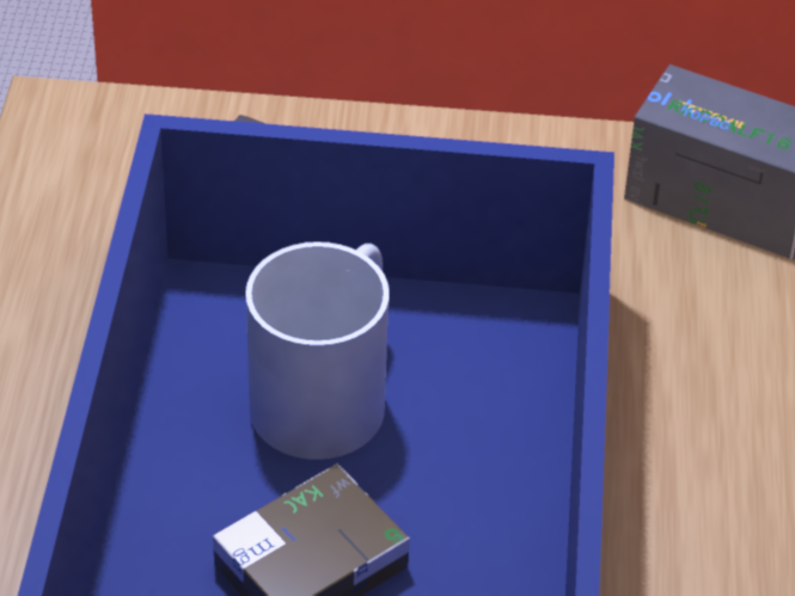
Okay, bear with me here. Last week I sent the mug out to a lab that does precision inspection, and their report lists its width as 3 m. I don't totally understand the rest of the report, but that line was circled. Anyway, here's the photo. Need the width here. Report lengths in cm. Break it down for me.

3 m can't be right, so I'll go by the picture.
Distance: about 138.1 cm
Edges: (248, 351), (386, 351)
Span in pixels = 386 - 248 = 138 px
Focal length: about 2310 px
Real span = distance * span in pixels / focal length = 138.1 * 138 / 2310 = 8.3 cm
